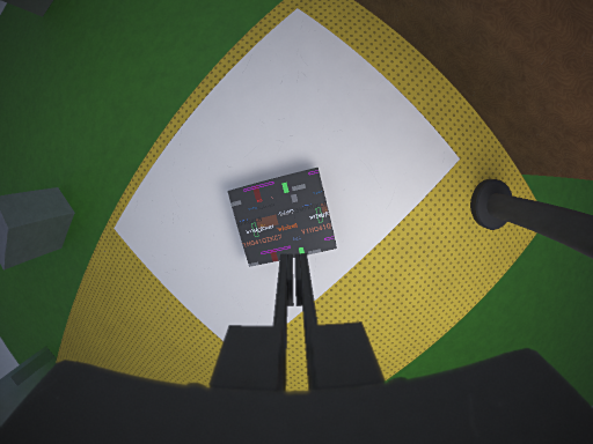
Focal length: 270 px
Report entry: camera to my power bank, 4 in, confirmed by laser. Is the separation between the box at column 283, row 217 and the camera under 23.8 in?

Yes

